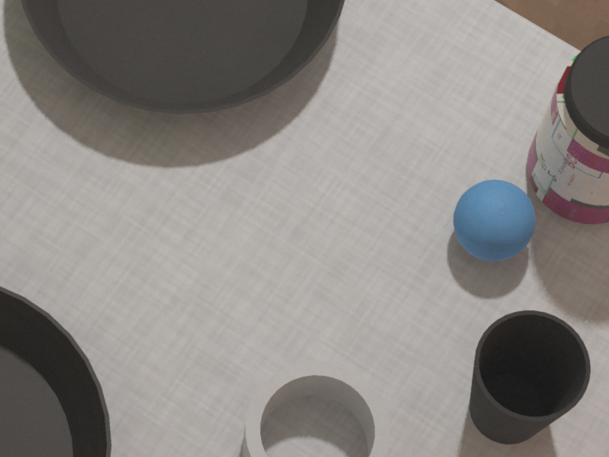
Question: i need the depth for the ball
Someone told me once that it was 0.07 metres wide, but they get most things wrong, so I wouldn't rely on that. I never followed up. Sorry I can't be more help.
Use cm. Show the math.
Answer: Physical span: about 5.6 cm
Endpoints: (465, 191), (523, 249)
Span in the image = sqrt((523 - 465)^2 + (249 - 191)^2) = 82 px
Focal length: about 1960 px
Depth = focal length * physical span / span in the image = 1960 * 5.6 / 82 = 133.9 cm
